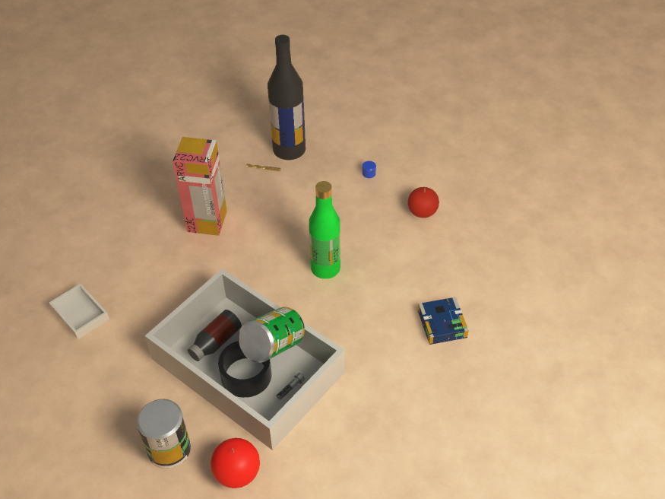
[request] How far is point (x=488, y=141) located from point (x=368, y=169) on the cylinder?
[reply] 0.31 meters
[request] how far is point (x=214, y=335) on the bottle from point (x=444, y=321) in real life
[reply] 0.43 meters
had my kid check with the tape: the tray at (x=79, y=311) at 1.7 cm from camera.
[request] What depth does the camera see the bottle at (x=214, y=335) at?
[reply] 1.58 meters
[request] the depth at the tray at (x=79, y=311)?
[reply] I think there's been a mix-up: it looks like 1.67 meters, not 1.7 cm.
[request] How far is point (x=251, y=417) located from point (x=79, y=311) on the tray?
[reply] 0.45 meters
